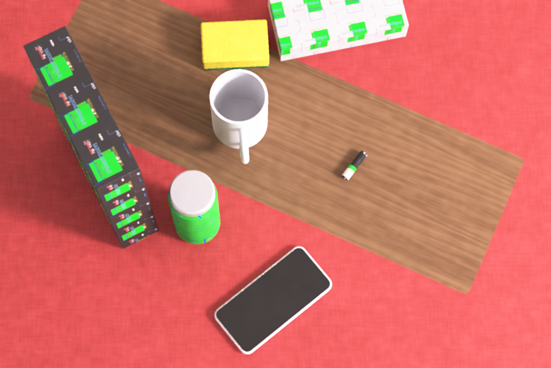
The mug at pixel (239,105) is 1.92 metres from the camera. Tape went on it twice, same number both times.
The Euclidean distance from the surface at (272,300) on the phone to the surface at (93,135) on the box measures 0.41 metres.
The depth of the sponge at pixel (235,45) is 1.91 metres.
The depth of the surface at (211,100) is 1.8 metres.
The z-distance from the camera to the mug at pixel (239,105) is 1.92 metres.
